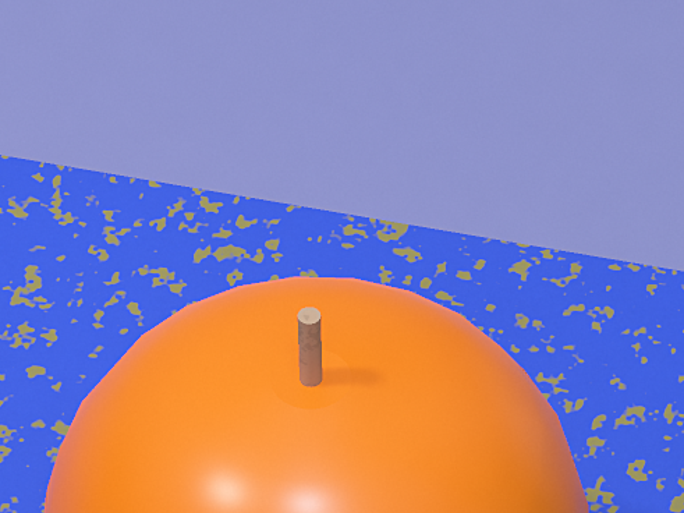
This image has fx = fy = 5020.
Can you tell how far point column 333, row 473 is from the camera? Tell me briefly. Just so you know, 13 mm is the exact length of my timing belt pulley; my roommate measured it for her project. Estimated at 540 mm.
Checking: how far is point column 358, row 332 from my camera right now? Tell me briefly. Its depth is about 554 mm.
